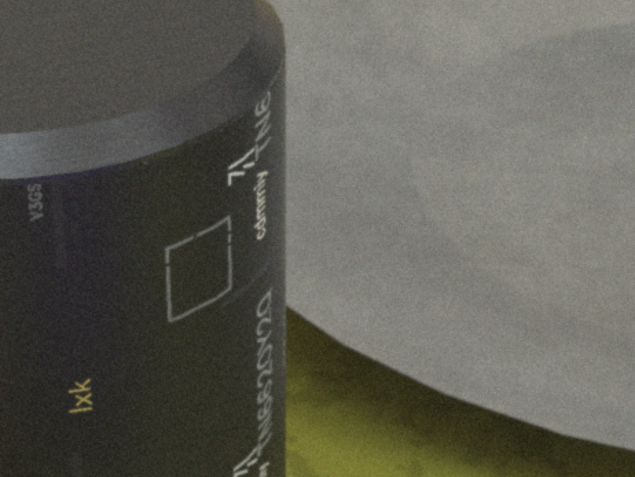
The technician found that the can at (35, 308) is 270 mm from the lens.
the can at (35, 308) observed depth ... 270 mm
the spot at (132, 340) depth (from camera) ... 278 mm
